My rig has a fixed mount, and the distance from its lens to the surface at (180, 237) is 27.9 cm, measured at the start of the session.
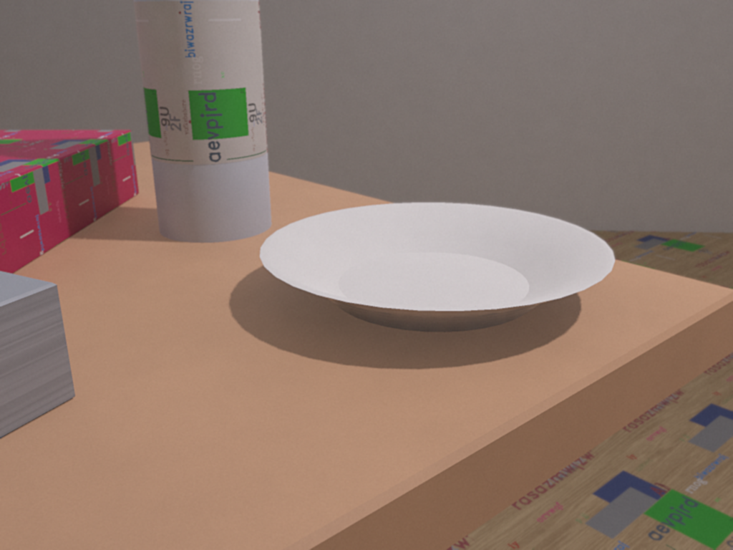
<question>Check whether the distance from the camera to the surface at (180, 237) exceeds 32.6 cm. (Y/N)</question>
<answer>N</answer>
